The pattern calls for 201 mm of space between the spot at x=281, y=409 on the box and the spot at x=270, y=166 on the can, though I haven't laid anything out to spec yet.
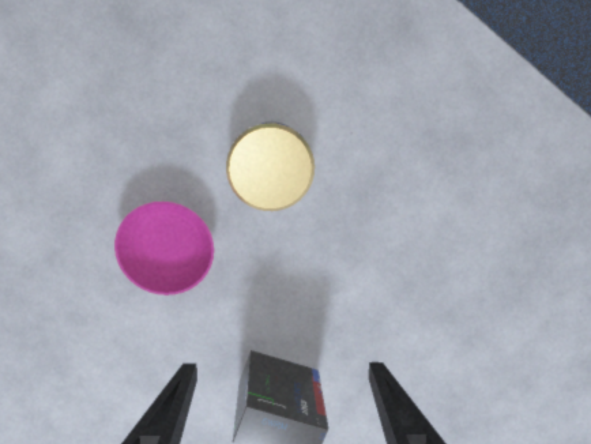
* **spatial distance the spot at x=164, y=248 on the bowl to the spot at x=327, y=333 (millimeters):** 203
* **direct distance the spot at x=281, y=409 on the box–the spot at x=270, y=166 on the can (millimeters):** 230
